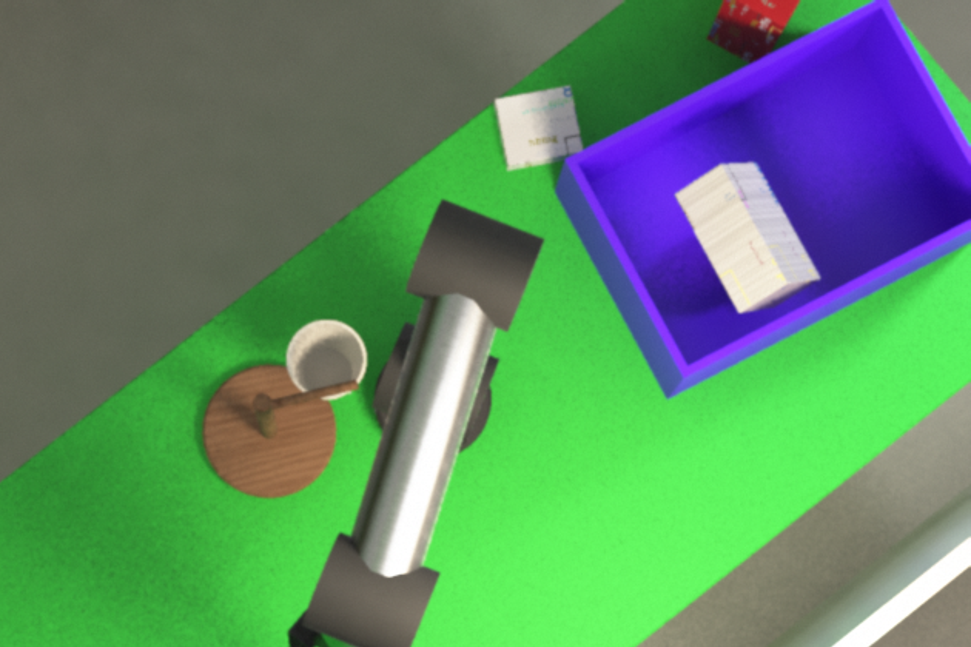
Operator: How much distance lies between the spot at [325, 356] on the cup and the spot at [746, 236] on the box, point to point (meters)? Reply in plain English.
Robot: About 0.46 metres apart.
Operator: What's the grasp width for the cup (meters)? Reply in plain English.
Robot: Maybe 0.08 metres.
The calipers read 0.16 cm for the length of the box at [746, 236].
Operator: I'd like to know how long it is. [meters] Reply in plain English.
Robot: 0.16 cm can't be right. It looks like about 0.16 metres.
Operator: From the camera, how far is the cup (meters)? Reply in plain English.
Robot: It's about 3.14 metres away.
